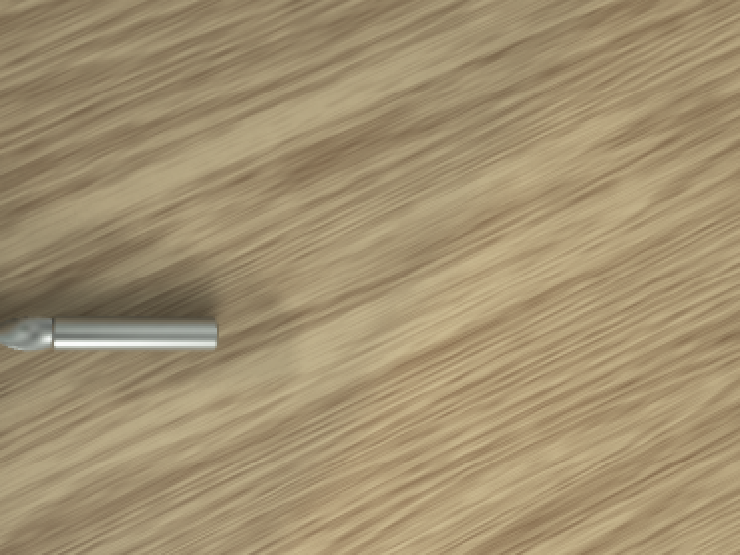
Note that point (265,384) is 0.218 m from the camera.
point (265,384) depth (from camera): 0.218 m
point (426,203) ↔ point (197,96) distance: 0.064 m
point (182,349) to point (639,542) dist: 0.17 m
